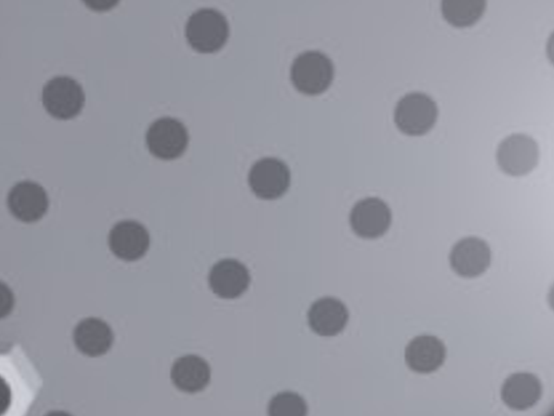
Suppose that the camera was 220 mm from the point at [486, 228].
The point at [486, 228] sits 220 mm from the camera.
